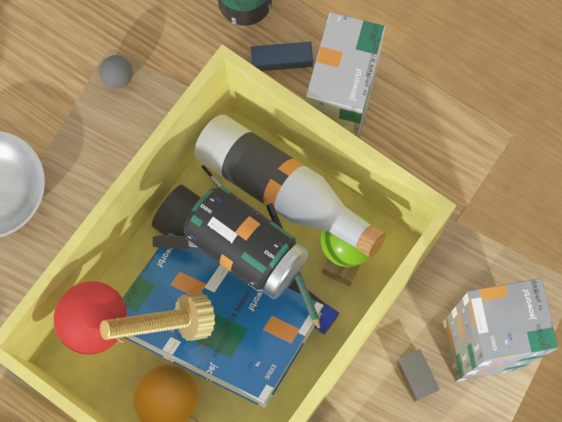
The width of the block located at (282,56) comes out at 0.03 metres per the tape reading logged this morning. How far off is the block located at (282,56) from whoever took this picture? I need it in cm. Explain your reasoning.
True span: about 3.0 cm, as given
Edges: (281, 44), (283, 69)
Span in pixels = sqrt((283 - 281)^2 + (69 - 44)^2) = 25 px
Focal length: about 1190 px
Distance = focal length * true span / span in pixels = 1190 * 3.0 / 25 = 142.8 cm
